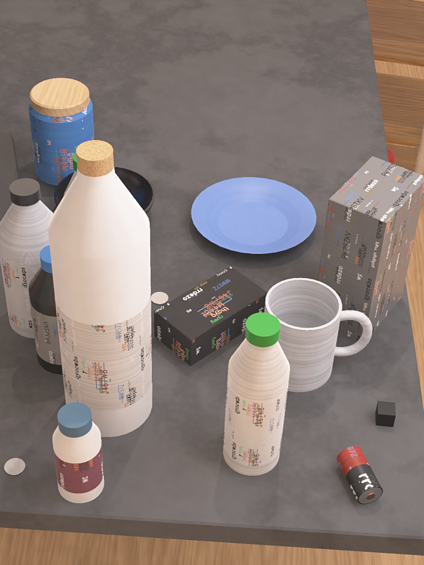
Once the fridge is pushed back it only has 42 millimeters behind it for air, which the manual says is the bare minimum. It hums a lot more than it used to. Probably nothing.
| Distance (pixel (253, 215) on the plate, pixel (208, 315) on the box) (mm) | 235 |
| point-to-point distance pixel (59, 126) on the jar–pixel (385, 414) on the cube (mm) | 540 |
